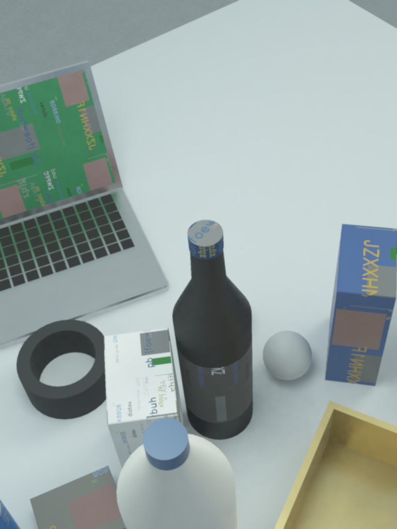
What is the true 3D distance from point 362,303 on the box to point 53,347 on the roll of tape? Approximately 376 millimetres.
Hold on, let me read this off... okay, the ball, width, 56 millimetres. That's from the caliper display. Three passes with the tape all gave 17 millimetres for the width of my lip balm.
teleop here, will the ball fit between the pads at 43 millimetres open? Nope.
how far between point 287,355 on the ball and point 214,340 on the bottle Approximately 177 millimetres.
